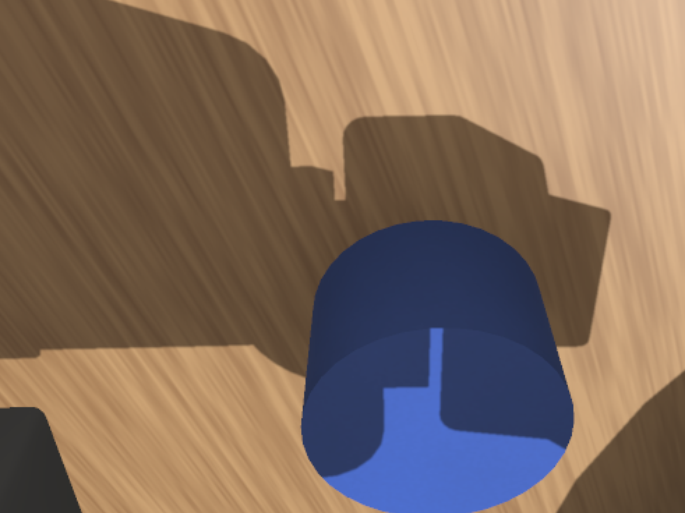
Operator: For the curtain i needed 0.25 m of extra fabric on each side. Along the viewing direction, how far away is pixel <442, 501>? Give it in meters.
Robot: About 0.104 m.
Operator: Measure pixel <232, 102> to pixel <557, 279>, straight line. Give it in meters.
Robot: About 0.052 m.
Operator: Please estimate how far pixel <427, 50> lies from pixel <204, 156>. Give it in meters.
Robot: About 0.032 m.
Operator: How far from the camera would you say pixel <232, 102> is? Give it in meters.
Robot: About 0.096 m.
